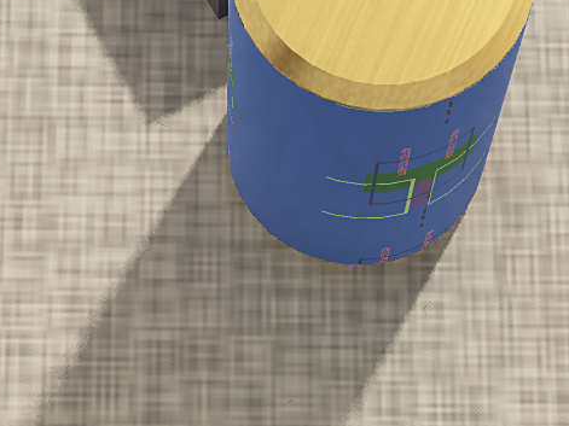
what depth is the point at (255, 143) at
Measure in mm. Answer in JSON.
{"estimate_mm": 634}
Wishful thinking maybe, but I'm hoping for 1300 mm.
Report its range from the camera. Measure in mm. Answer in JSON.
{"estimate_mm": 634}
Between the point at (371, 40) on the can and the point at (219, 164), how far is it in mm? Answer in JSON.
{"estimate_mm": 127}
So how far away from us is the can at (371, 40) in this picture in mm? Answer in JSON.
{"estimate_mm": 575}
